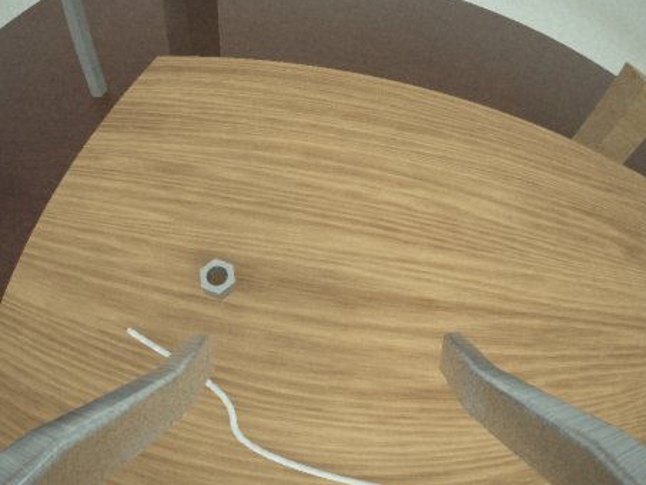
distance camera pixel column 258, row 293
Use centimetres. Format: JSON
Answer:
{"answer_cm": 25.1}
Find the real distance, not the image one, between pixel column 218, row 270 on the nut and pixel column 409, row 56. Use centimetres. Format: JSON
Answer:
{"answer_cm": 219}
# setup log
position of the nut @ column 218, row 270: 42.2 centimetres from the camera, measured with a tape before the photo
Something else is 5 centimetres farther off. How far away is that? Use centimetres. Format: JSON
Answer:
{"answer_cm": 47.2}
